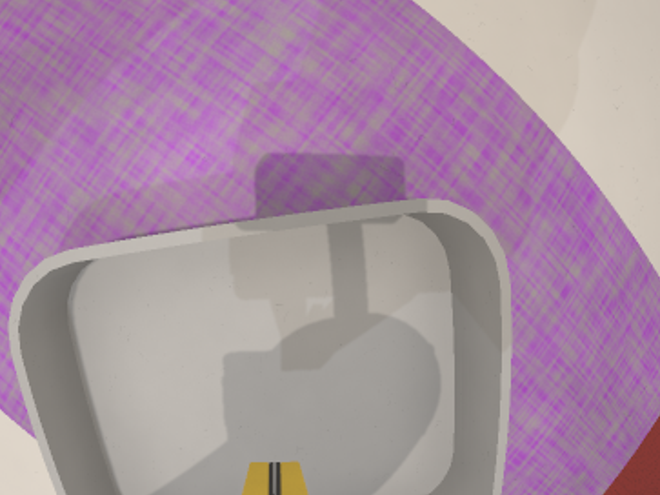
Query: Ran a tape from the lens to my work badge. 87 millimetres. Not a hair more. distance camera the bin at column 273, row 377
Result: Somewhere near 209 millimetres.
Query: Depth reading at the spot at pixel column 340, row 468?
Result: Close to 219 millimetres.
